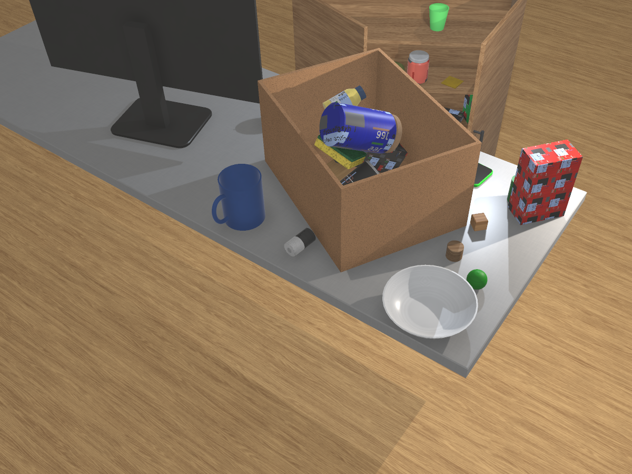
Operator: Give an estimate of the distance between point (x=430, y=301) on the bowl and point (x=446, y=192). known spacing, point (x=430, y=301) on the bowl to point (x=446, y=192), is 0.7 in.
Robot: About 0.7 ft, going by the photo. Is 0.7 in a typo?
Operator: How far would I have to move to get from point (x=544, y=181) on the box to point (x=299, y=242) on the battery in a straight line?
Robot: around 1.7 ft
